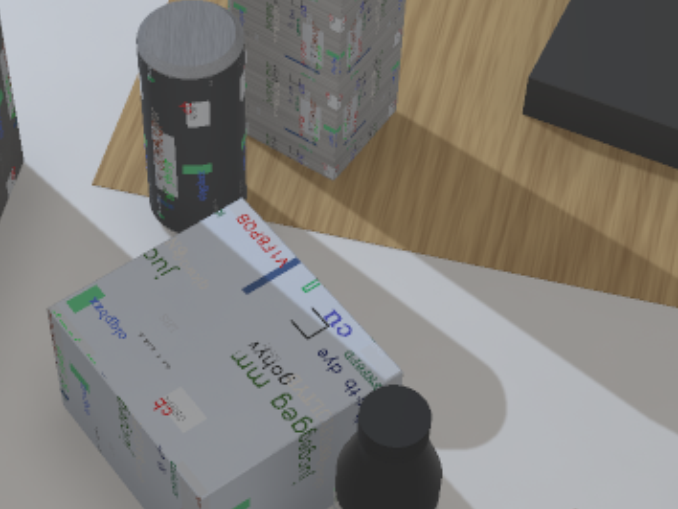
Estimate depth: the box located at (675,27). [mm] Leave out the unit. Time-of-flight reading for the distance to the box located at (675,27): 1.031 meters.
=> 1031
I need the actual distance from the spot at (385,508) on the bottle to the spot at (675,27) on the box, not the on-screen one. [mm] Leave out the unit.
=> 401
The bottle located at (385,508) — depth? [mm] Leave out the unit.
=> 756
